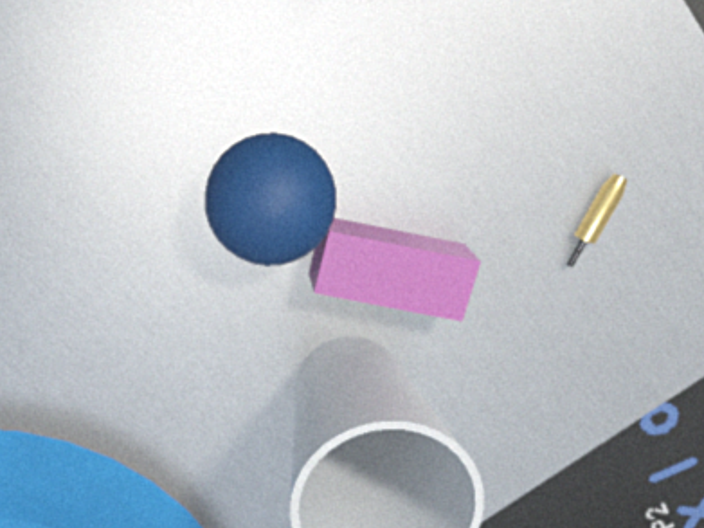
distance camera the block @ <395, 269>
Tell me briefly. The block @ <395, 269> sits 42.1 cm from the camera.
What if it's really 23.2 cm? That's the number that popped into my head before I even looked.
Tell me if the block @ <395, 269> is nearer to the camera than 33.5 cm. no
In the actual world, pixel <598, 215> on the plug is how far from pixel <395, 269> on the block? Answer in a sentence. Between pixel <598, 215> on the plug and pixel <395, 269> on the block, the distance is 9.8 cm.
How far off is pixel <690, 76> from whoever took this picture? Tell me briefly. The depth at pixel <690, 76> is 44.5 cm.
